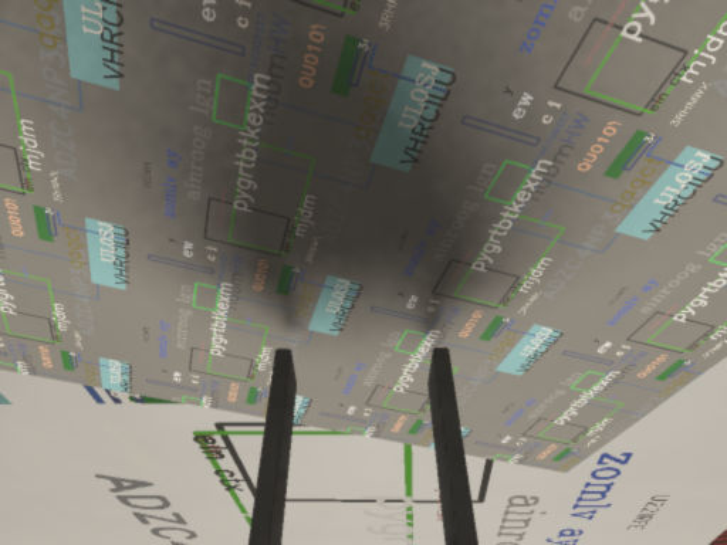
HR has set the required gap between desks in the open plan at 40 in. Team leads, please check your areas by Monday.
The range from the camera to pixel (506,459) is 7.2 in.
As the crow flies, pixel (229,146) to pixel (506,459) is 5.7 in.
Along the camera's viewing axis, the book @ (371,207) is 4.2 in out.
